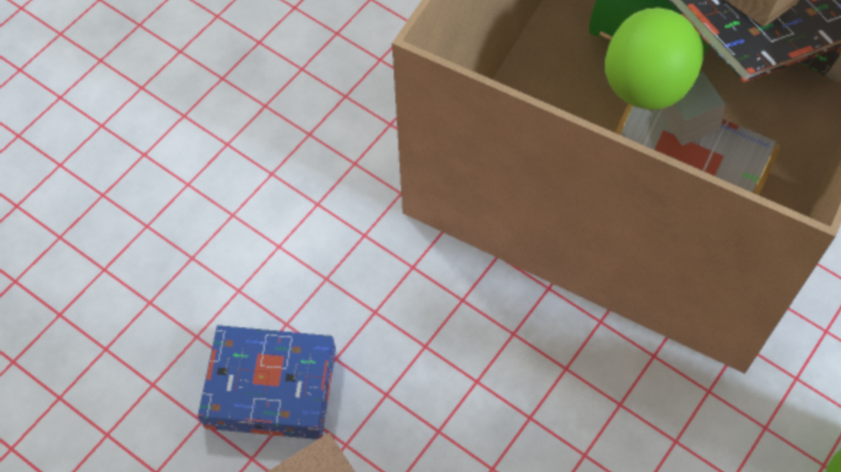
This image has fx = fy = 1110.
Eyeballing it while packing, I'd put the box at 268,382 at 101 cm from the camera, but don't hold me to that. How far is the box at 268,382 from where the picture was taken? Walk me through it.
Physical size ≈ 9.1 cm
Opposite edges: (205, 376), (329, 388)
Apparent size = sqrt((329 - 205)^2 + (388 - 376)^2) = 125 px
Distance from the camera = focal length * physical size / apparent size = 1110 * 9.1 / 125 = 80.8 cm
